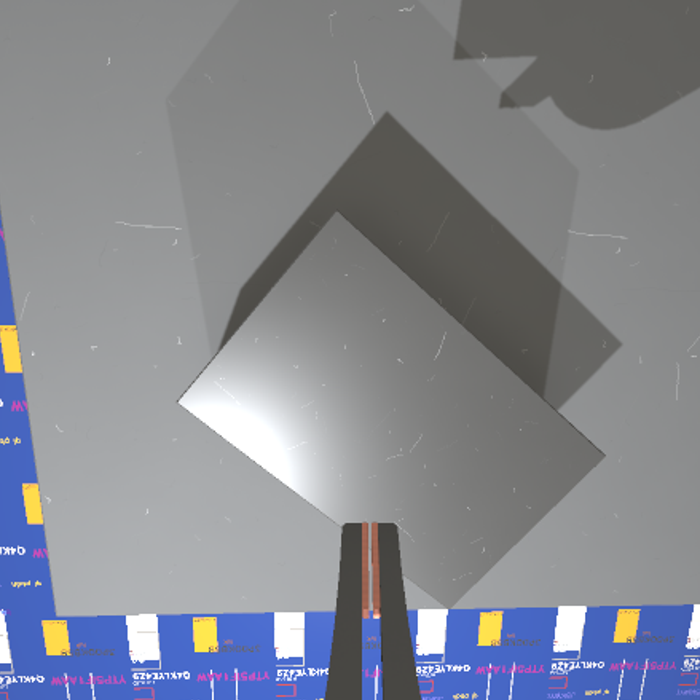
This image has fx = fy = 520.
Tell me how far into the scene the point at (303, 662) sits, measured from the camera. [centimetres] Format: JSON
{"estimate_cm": 140.7}
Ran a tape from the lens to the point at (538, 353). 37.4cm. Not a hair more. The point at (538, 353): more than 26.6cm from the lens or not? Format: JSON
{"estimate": true}
